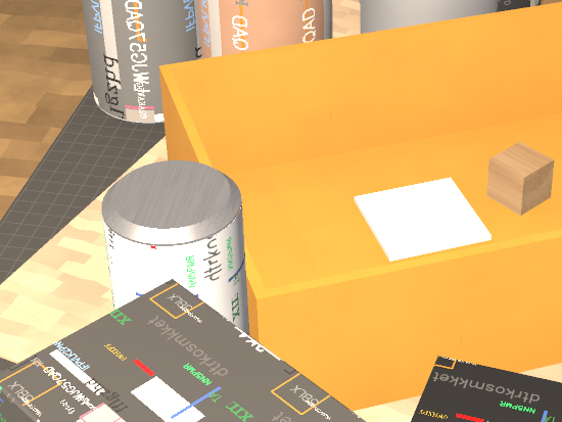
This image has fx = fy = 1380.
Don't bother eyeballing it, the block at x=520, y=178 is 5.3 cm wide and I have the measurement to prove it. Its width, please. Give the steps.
Real span = 5.3 cm (from the question)
There's nothing to calculate: the width is 5.3 cm.
